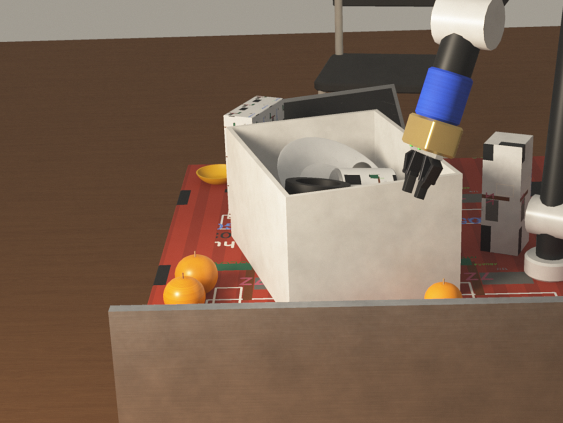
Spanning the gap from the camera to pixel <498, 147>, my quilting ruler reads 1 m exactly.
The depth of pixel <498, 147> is 1 m.
